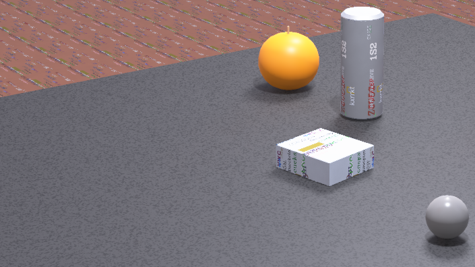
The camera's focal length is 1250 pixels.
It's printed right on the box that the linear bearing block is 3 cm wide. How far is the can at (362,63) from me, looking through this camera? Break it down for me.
Actual size ≈ 5.2 cm
Edges: (340, 63), (383, 63)
Apparent size = 383 - 340 = 43 px
Depth = focal length * actual size / apparent size = 1250 * 5.2 / 43 = 151.2 cm
